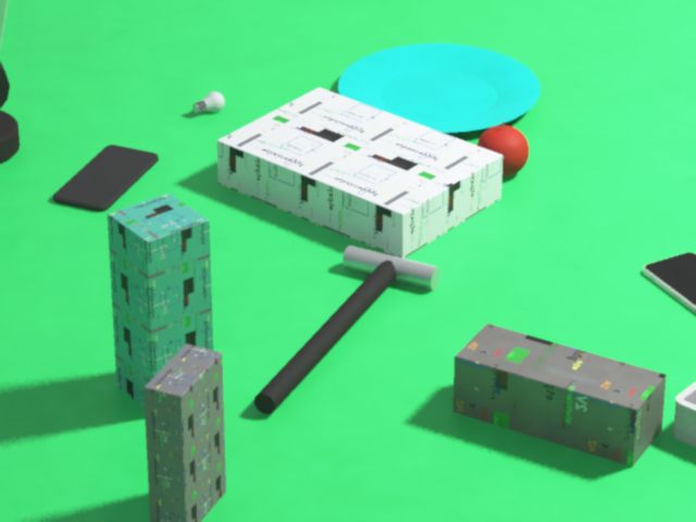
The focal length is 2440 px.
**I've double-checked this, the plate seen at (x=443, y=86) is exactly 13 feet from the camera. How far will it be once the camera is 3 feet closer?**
10 feet

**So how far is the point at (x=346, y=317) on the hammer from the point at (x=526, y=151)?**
approx. 1.7 feet

